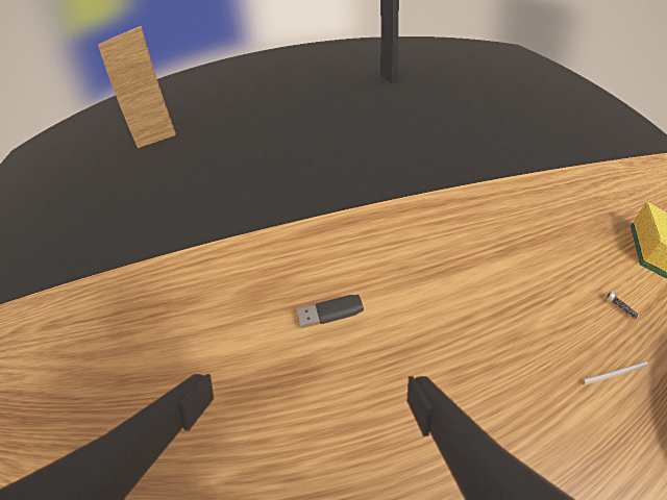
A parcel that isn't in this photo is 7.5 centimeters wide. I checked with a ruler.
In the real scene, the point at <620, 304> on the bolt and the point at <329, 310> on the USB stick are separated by 22.4 centimeters, point to point.
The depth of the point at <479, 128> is 176.2 centimeters.
